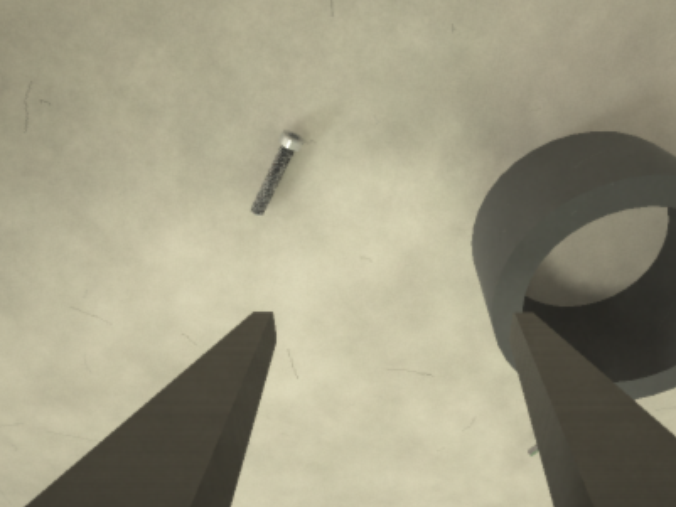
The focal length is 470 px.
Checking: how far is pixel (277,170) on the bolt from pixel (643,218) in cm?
15.8 cm
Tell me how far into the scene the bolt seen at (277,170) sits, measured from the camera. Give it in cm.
18.9 cm
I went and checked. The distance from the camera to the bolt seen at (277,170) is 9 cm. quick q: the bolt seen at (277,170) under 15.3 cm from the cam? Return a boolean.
true
